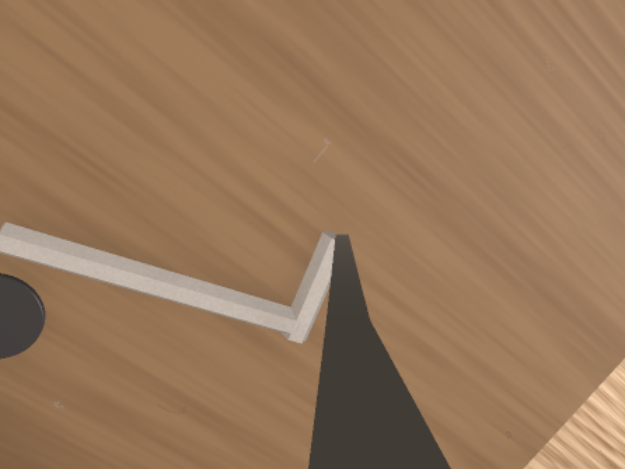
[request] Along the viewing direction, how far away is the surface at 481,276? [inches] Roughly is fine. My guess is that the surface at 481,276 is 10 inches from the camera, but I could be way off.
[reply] 7 inches, roughly.
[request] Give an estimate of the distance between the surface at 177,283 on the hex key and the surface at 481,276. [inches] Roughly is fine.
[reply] My estimate is 3 inches.
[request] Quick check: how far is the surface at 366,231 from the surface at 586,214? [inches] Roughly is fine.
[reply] Looks like 3 inches.
